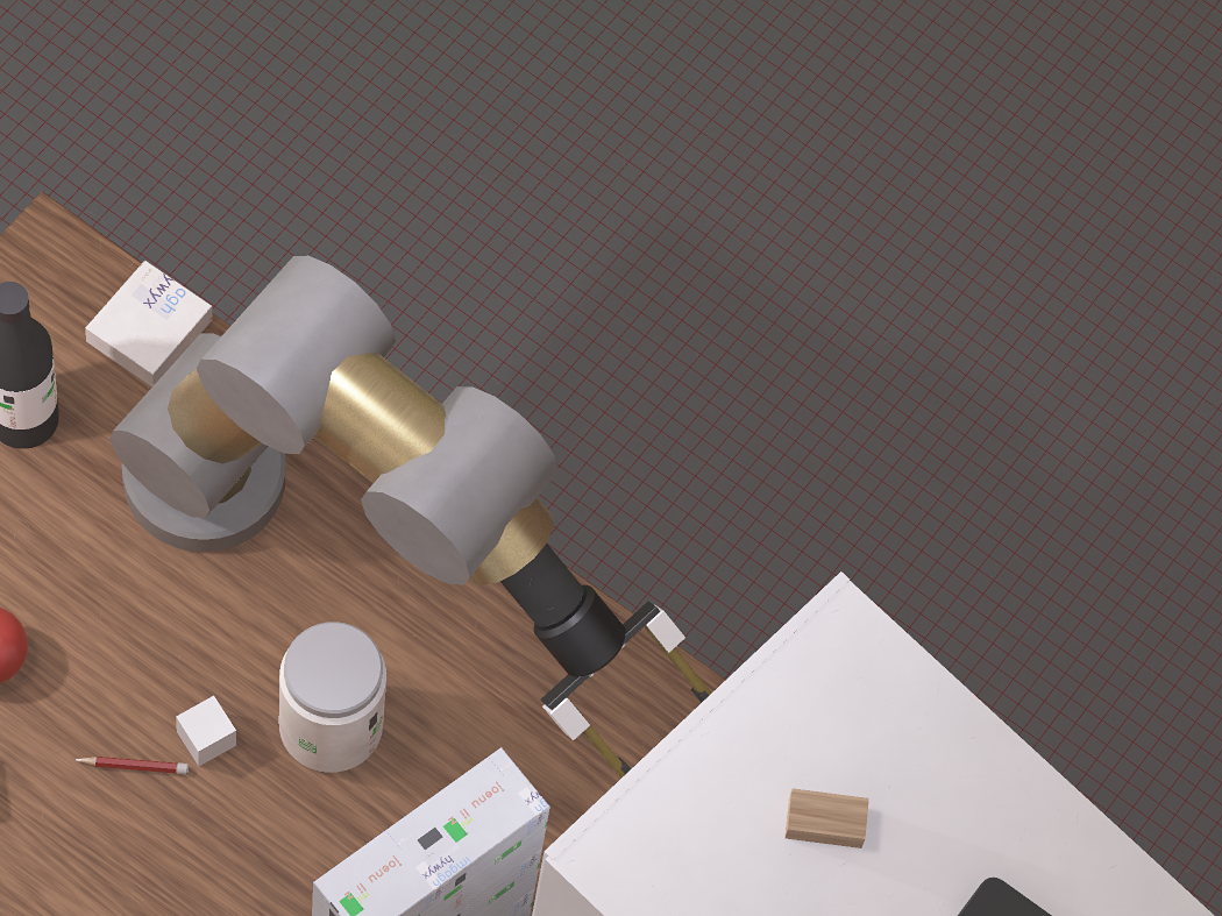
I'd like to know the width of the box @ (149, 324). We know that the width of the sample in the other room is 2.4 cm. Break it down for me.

Depth ~ 368.6 cm
Opposite edges: (115, 293), (182, 353)
Size in the image = sqrt((182 - 115)**2 + (353 - 293)**2) = 90 px
Focal length ~ 4260 px
True size = depth * size in the image / focal length = 368.6 * 90 / 4260 = 7.8 cm
